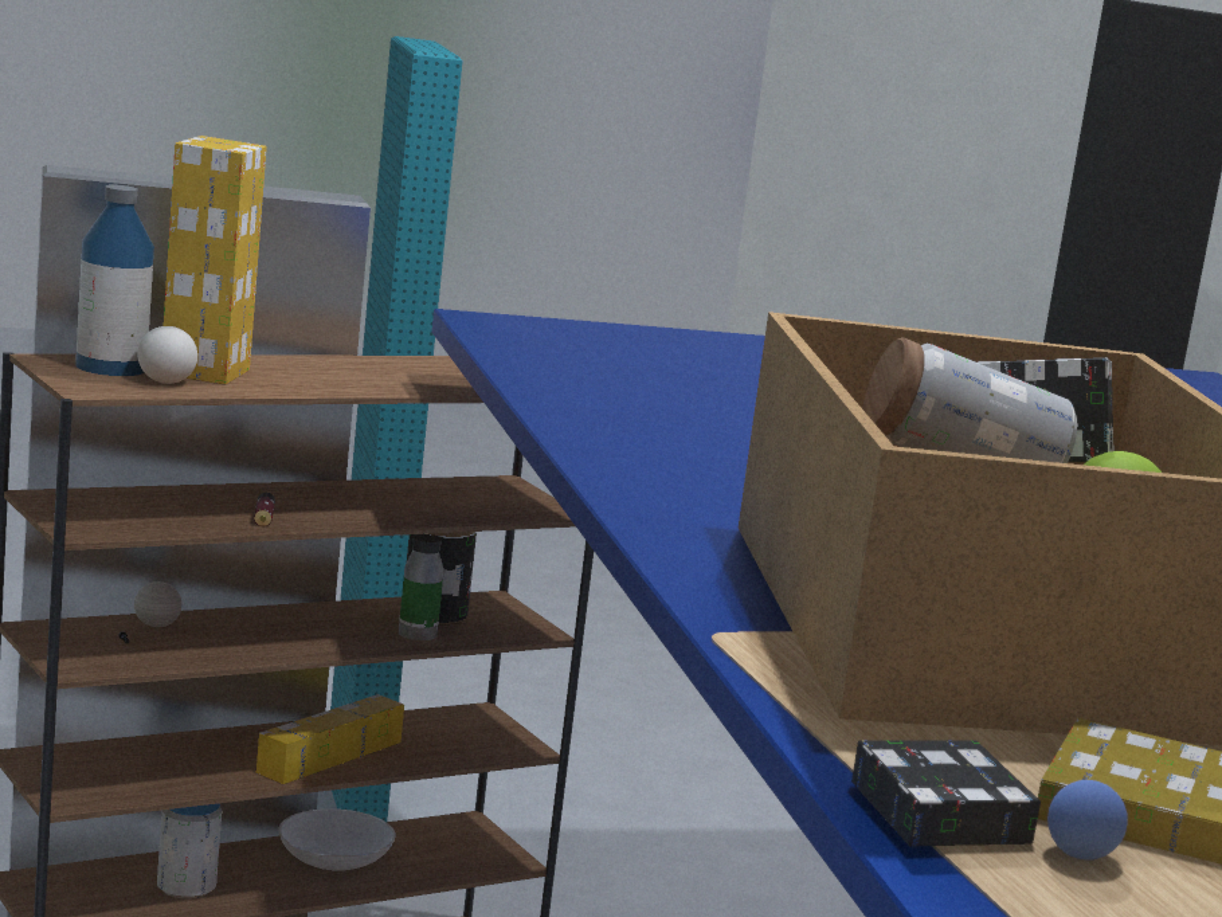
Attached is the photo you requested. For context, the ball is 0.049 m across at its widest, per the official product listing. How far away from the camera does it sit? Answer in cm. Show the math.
True size = 4.9 cm (from the question)
Endpoints: (1059, 791), (1115, 847)
Size in pixels = √((1115 − 1059)² + (847 − 791)²) = 79 px
Focal length ≈ 2260 px
Distance = focal length × true size / size in pixels = 2260 × 4.9 / 79 = 140.2 cm
